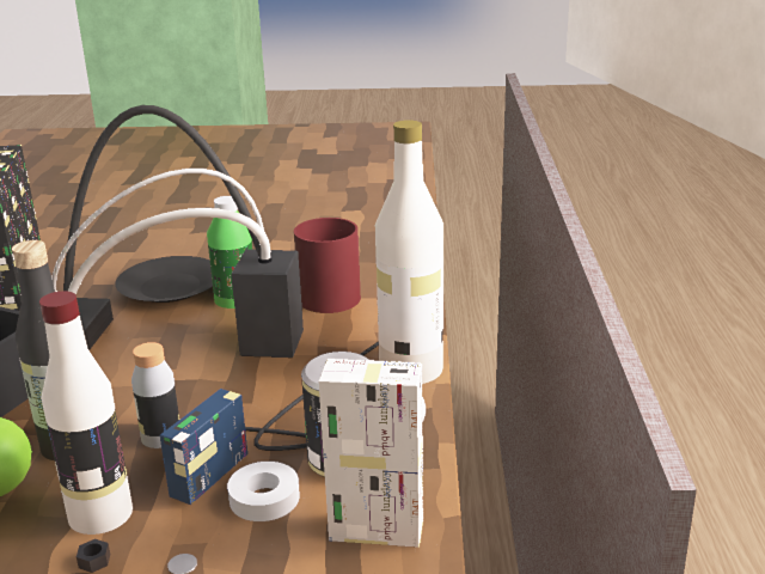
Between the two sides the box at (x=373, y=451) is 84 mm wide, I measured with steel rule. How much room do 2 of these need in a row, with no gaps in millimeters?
168 mm.
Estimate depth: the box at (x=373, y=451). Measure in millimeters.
803 mm.
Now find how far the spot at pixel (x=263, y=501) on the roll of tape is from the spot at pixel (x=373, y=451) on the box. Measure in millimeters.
141 mm.
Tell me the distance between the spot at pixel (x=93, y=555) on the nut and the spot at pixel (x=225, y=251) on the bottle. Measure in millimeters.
490 mm.
